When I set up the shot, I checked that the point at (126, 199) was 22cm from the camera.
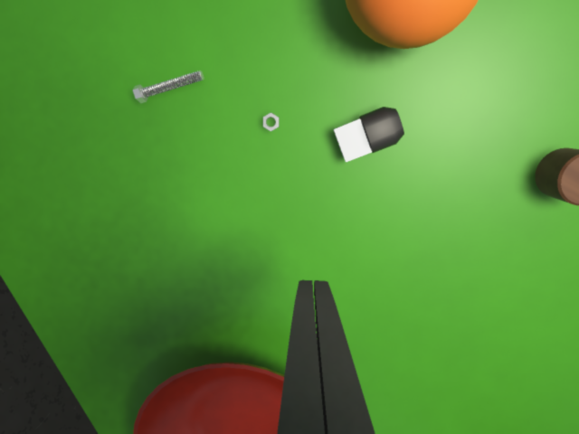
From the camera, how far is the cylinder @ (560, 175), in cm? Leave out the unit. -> 17
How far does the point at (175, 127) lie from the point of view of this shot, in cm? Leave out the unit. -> 21
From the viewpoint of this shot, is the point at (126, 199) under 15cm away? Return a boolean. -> False
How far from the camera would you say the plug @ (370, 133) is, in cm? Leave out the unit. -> 18
